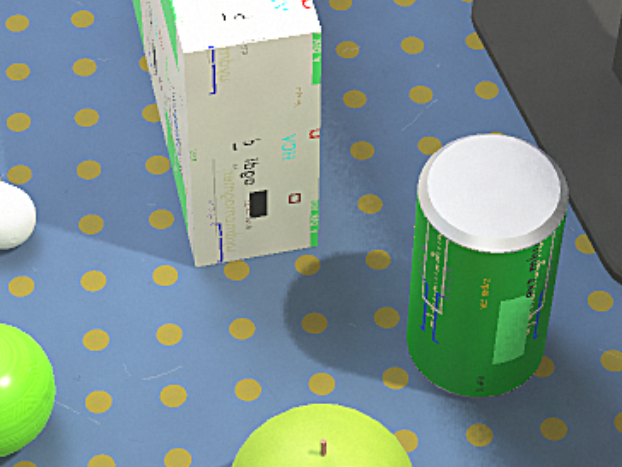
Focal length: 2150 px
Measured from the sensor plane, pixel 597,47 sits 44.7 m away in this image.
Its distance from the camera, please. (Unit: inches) About 44.7 inches, going by the photo. Is 44.7 m a typo?
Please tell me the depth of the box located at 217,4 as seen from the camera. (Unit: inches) around 37.3 inches
